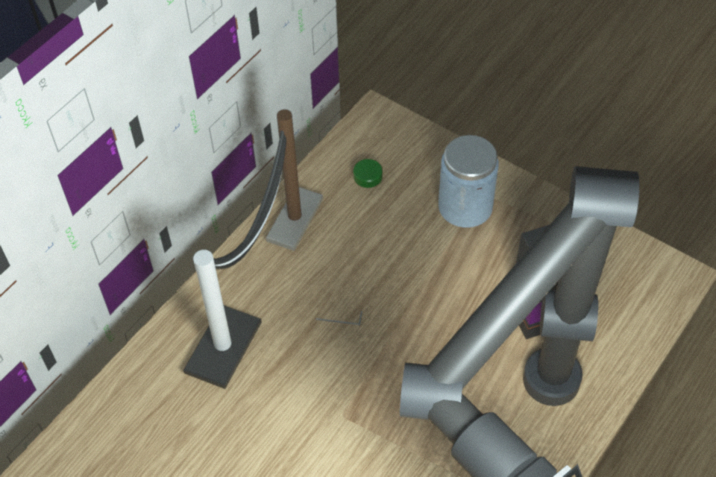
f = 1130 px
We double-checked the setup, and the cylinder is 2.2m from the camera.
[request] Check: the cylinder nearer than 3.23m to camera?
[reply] yes
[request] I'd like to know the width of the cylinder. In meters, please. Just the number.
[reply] 0.06
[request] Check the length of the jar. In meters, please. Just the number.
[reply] 0.18
